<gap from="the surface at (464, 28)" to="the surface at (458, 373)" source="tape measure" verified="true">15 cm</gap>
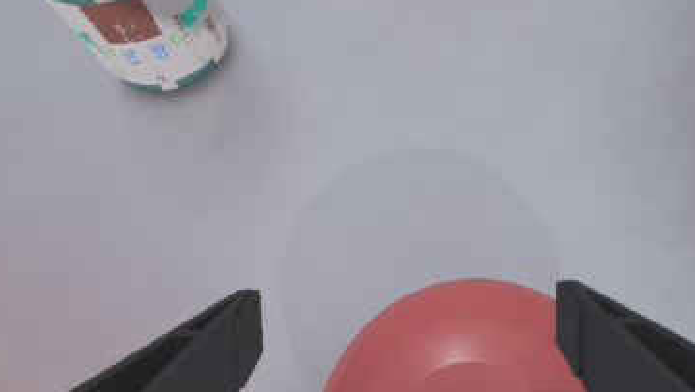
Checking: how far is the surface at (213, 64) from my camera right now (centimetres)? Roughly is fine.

approximately 25 cm

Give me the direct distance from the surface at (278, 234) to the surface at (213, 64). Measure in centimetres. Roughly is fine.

approximately 8 cm

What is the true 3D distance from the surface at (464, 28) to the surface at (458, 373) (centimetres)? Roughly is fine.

15 cm

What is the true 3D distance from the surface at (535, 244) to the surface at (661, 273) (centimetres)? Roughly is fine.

approximately 5 cm

